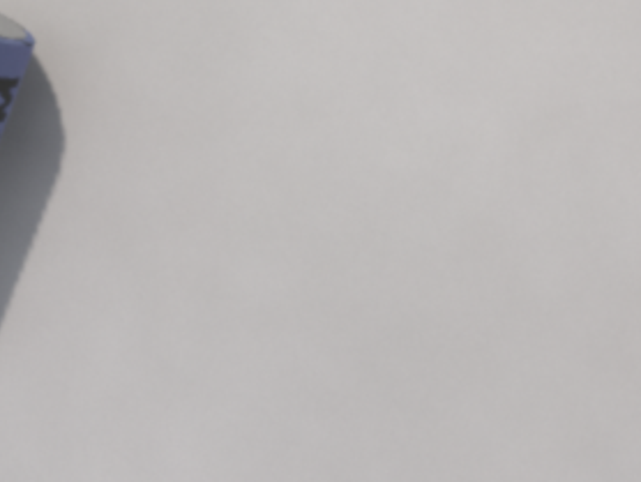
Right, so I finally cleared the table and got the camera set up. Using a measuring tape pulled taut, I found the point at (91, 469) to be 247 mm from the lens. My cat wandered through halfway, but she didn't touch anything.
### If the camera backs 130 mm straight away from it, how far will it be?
377 mm

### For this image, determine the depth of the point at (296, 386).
approximately 236 mm

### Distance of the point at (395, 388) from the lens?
approximately 232 mm

